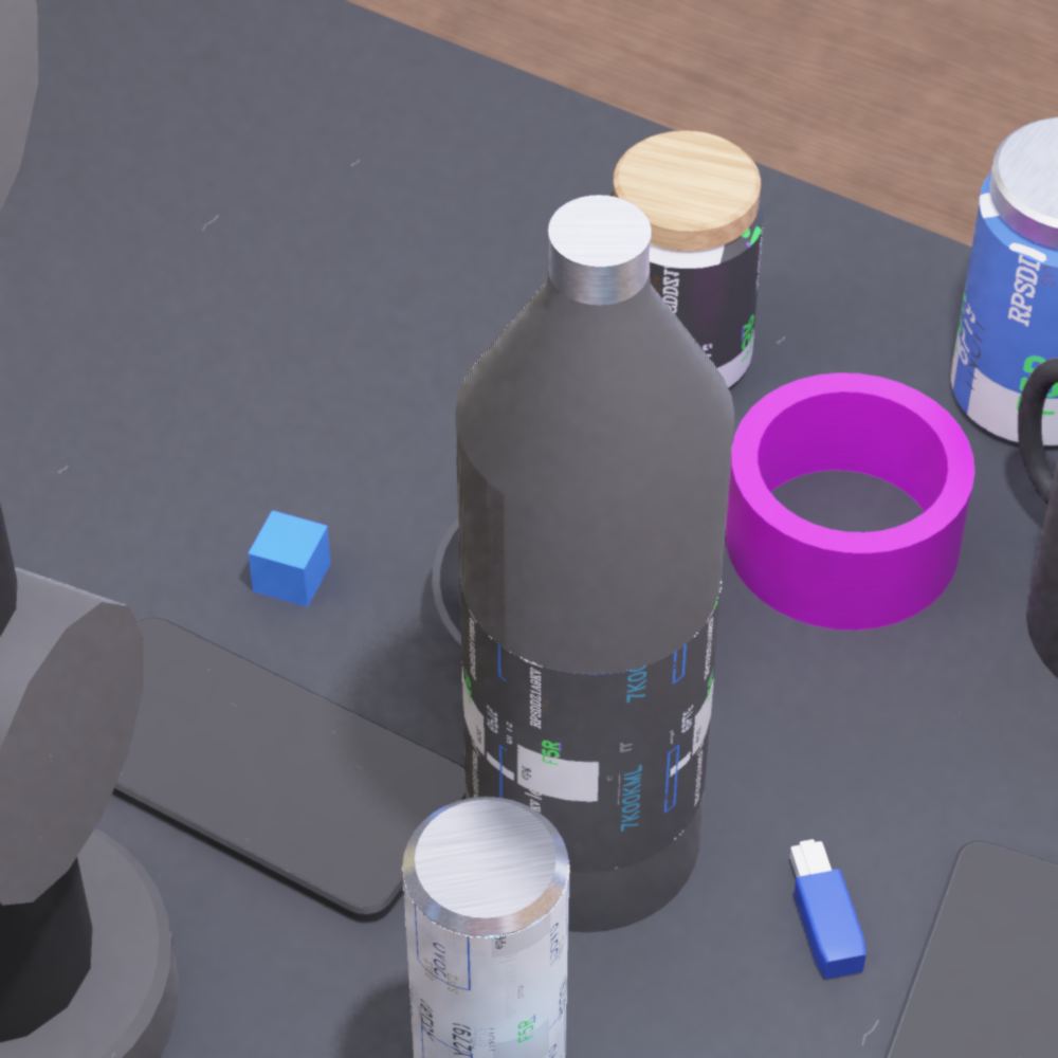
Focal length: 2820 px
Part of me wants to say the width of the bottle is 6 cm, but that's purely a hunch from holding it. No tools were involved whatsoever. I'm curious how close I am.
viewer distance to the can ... 88 cm
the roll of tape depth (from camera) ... 117 cm
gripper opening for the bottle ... 9 cm
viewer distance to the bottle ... 88 cm
